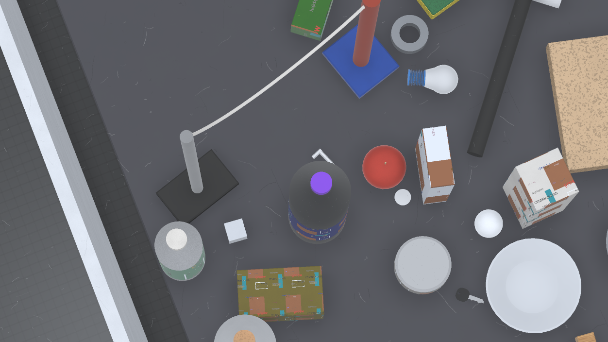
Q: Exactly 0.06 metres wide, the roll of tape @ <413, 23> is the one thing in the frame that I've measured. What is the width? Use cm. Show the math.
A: Actual size = 6.0 cm (your figure)
Answer: 6.0 cm
